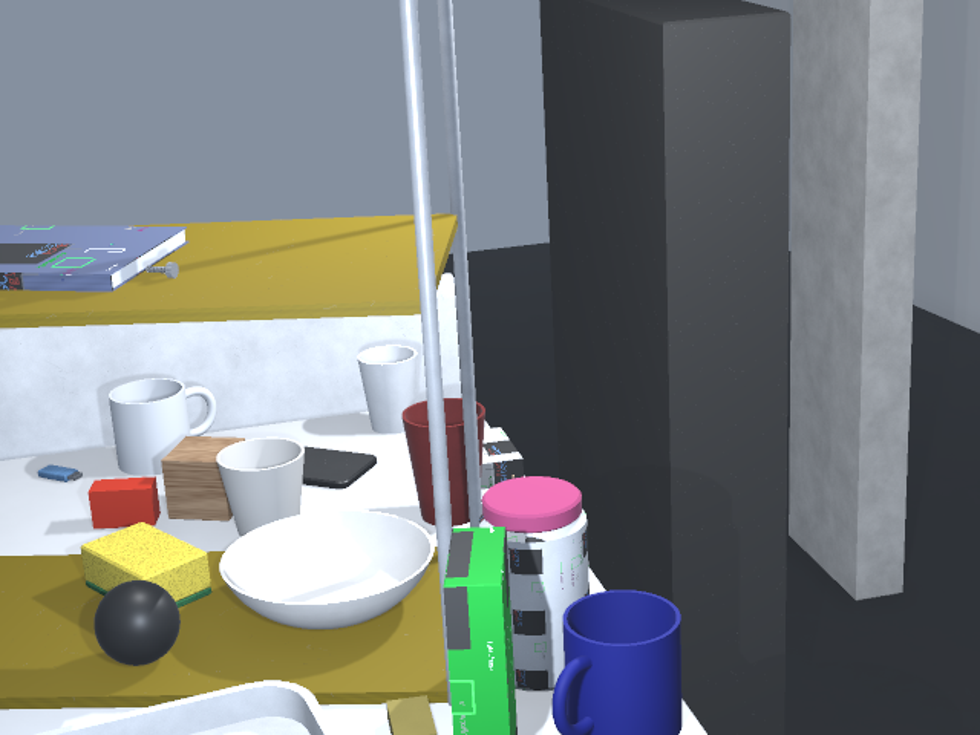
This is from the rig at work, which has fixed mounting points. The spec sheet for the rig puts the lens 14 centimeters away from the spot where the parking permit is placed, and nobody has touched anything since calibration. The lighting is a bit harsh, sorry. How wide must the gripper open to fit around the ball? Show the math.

Distance from the camera ≈ 124.9 cm
Edges: (106, 653), (167, 592)
Span in pixels = √((167 − 106)² + (653 − 592)²) = 86 px
Focal length ≈ 1600 px
Actual span = distance from the camera × span in pixels ÷ focal length = 124.9 × 86 ÷ 1600 = 6.7 cm
